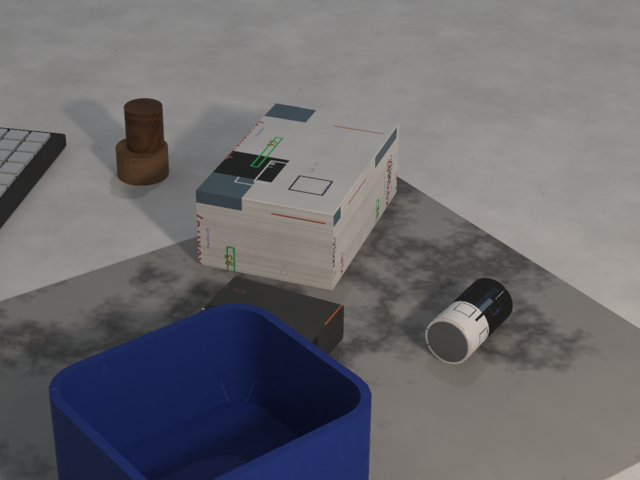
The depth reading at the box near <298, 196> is 96.3 centimeters.
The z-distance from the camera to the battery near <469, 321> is 88.8 centimeters.
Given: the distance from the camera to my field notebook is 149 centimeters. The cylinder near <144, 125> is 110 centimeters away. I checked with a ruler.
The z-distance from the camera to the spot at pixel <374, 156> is 102.8 centimeters.
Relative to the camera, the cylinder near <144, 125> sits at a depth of 110 centimeters.
